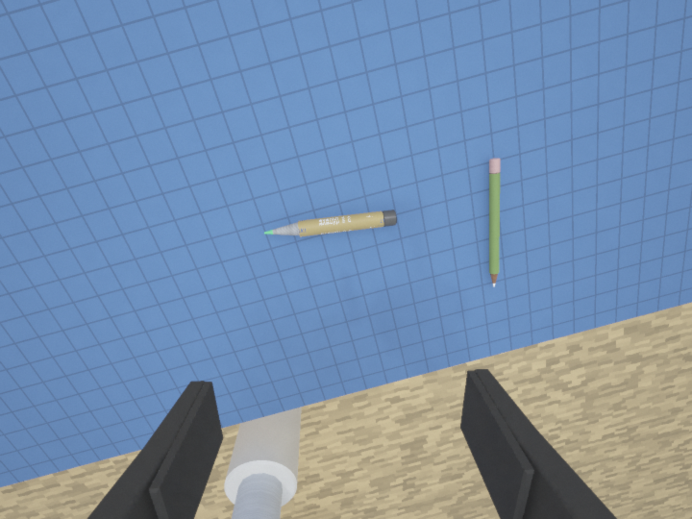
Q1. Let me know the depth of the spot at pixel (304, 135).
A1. 0.301 m.

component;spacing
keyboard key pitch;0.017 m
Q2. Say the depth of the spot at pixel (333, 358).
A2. 0.384 m.

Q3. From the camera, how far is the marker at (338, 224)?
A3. 0.315 m.

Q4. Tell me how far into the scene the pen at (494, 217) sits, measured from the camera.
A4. 0.332 m.

